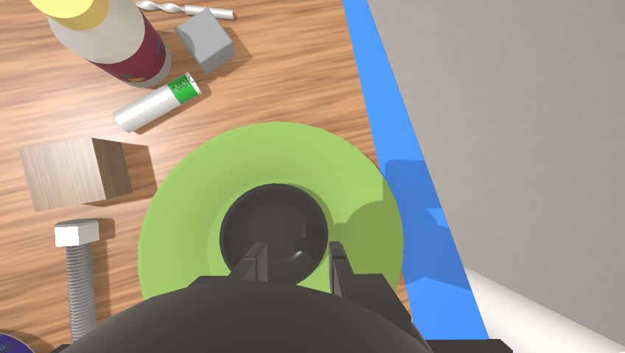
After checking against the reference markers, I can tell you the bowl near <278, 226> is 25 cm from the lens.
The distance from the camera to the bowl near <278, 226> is 25 cm.
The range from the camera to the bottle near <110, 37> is 16 cm.
